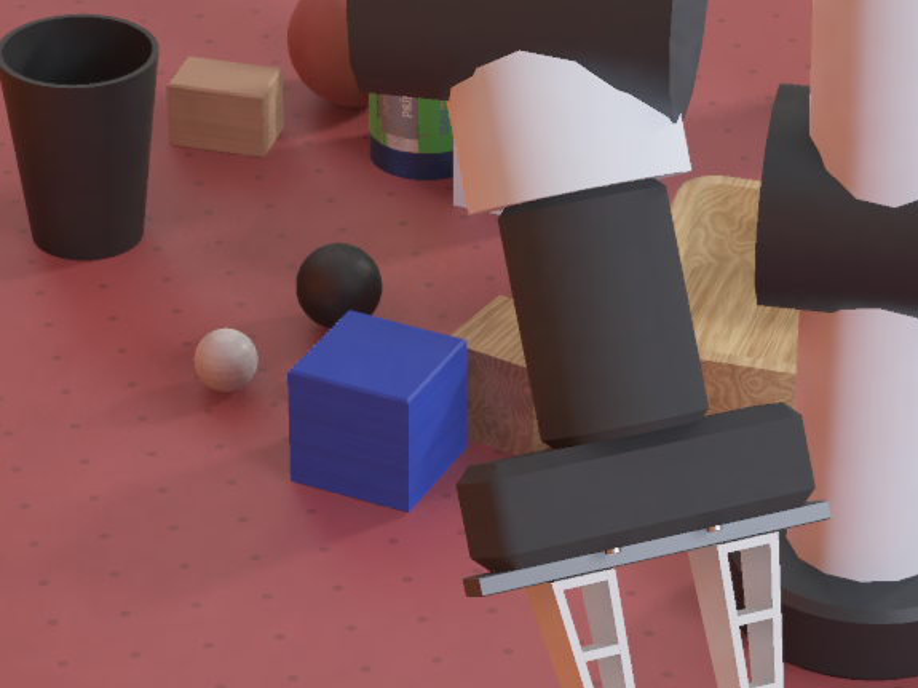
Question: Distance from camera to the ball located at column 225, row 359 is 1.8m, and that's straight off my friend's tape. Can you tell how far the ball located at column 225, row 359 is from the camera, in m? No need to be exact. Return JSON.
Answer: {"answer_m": 1.8}

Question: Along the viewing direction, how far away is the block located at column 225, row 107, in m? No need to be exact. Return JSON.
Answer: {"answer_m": 2}

